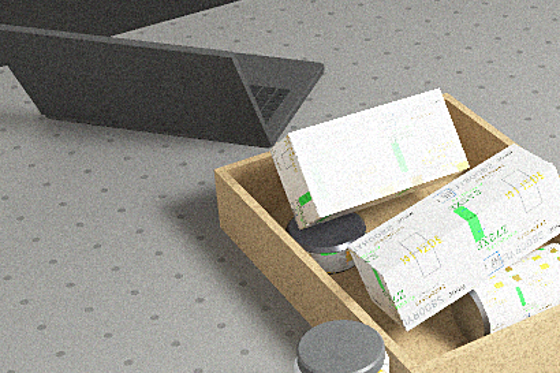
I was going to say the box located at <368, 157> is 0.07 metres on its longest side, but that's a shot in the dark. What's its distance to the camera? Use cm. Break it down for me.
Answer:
Physical span ≈ 19.4 cm
Endpoints: (283, 185), (454, 128)
Span in pixels = √((454 − 283)² + (185 − 128)²) = 180 px
Focal length ≈ 1380 px
Distance = focal length × physical span ÷ span in pixels = 1380 × 19.4 ÷ 180 = 148.7 cm
